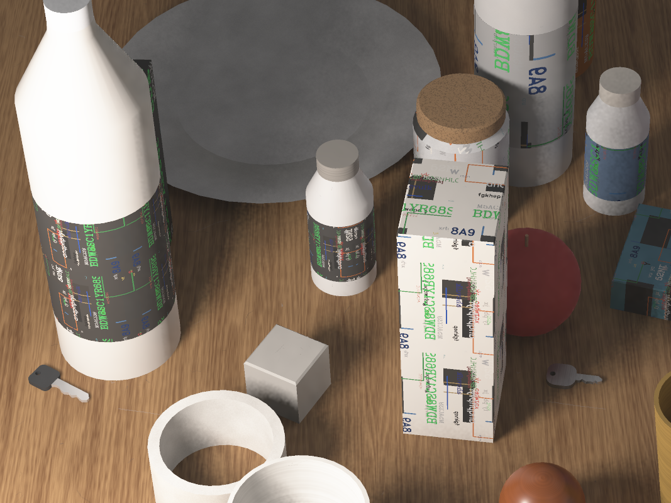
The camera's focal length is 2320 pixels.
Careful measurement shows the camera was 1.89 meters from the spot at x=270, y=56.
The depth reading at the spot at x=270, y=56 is 1.89 meters.
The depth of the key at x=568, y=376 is 1.63 meters.
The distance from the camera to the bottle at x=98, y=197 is 1.53 meters.
